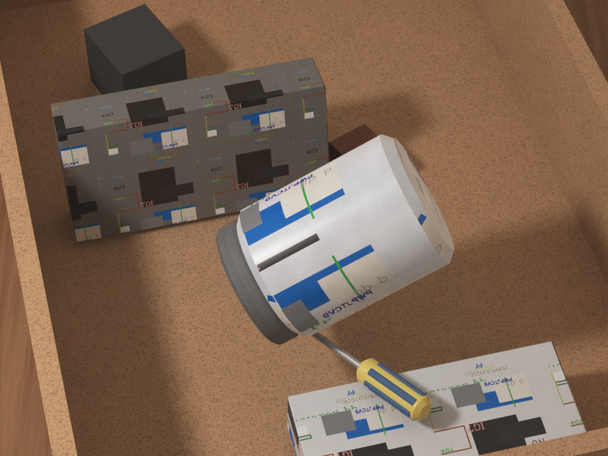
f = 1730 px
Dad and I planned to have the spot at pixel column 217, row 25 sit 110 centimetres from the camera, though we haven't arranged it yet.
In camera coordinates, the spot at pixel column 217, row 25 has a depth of 136.5 centimetres.
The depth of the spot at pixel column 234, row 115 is 117.3 centimetres.
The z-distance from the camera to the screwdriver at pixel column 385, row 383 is 104.7 centimetres.
